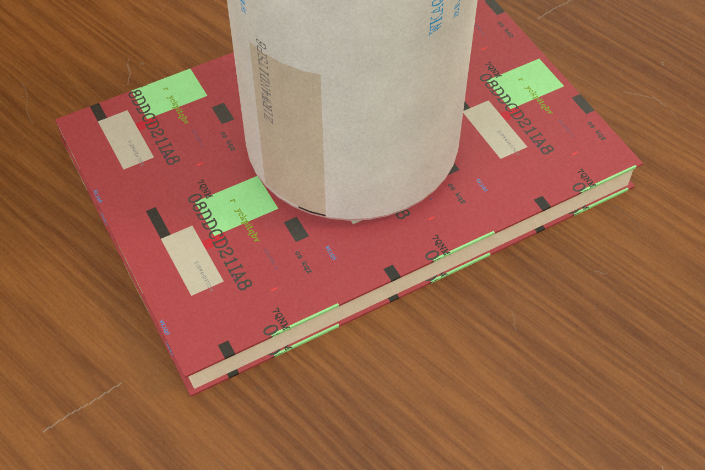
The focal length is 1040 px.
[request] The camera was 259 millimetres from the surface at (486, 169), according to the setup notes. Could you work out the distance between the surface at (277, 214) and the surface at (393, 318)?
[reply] roughly 38 millimetres
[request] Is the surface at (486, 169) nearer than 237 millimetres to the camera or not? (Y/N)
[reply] N
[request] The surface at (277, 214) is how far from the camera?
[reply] roughly 251 millimetres
